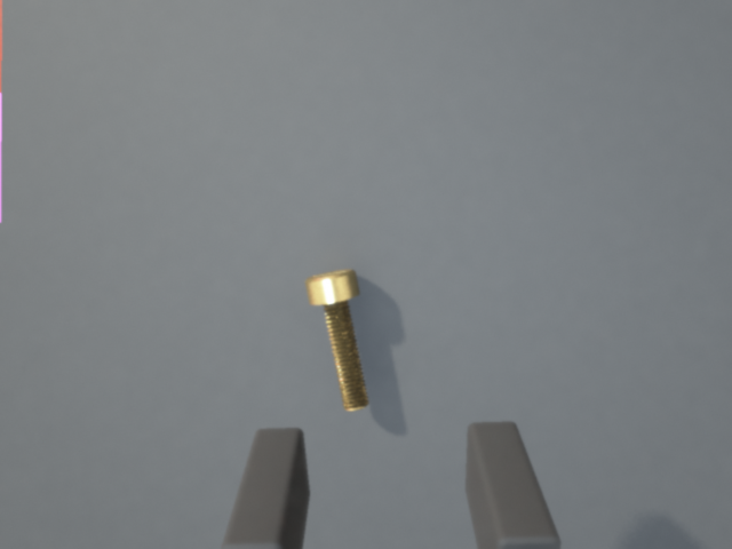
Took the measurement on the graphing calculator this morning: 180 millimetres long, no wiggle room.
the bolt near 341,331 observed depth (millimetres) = 118
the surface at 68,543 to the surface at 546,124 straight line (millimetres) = 173
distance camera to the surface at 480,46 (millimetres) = 109
